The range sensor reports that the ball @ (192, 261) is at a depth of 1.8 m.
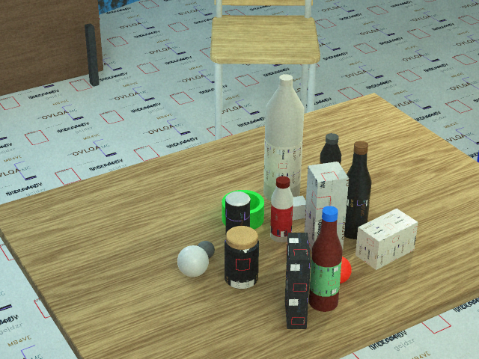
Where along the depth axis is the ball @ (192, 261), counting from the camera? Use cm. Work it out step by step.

Depth ≈ 180.0 cm (from the question)
Answer: 180.0 cm
